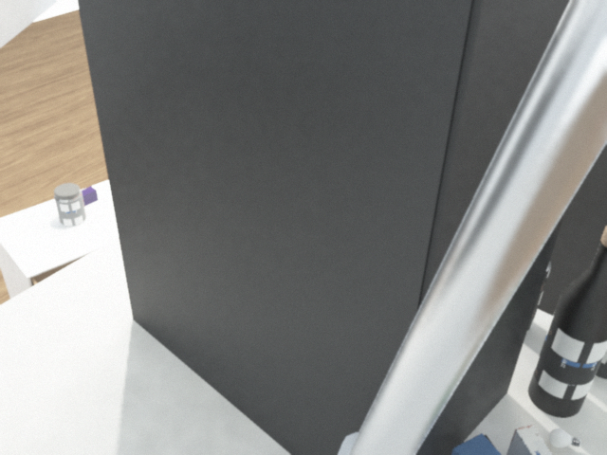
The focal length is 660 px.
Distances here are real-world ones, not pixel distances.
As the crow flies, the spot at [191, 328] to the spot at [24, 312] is 33.3 cm.
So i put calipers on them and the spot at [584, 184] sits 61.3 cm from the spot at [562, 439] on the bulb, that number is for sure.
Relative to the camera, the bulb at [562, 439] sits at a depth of 87.7 cm.
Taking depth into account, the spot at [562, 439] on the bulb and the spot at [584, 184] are 61.3 cm apart.
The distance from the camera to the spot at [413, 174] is 51.5 cm.
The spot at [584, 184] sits 131.6 cm from the camera.
